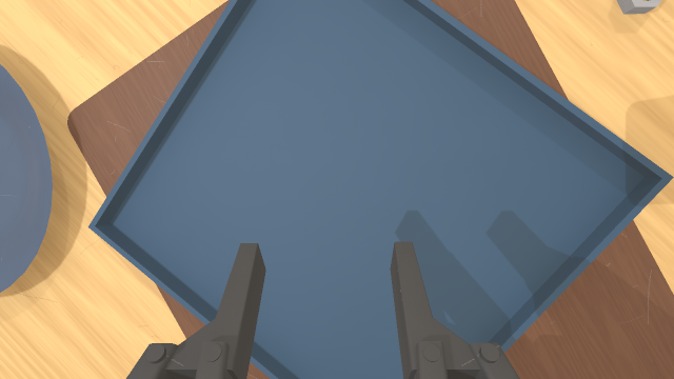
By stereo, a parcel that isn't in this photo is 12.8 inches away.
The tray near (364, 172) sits 9.2 inches from the camera.
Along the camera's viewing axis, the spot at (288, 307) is 9.9 inches out.
